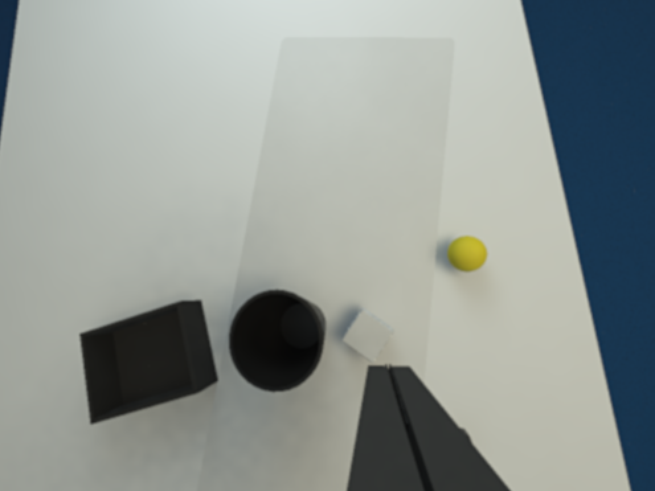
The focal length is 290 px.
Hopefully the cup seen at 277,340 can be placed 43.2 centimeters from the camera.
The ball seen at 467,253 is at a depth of 25.9 centimeters.
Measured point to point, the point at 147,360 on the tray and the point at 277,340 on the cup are 15.6 centimeters apart.
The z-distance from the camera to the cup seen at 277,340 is 28.1 centimeters.
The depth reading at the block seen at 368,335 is 25.8 centimeters.
